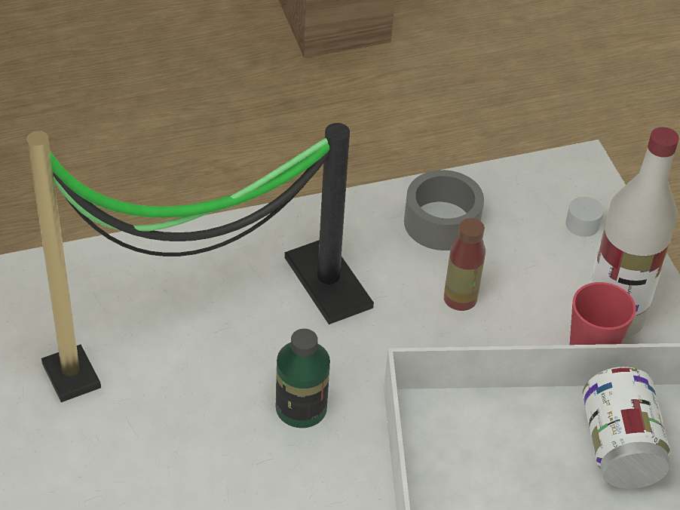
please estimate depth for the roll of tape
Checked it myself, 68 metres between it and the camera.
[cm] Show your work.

68 metres can't be right, so I'll go by the picture.
Actual span ~ 9.6 cm
Edge pixels: (405, 203), (481, 216)
Span in pixels = sqrt((481 - 405)**2 + (216 - 203)**2) = 77 px
Focal length ~ 1530 px
Depth = focal length * actual span / span in pixels = 1530 * 9.6 / 77 = 190.8 cm
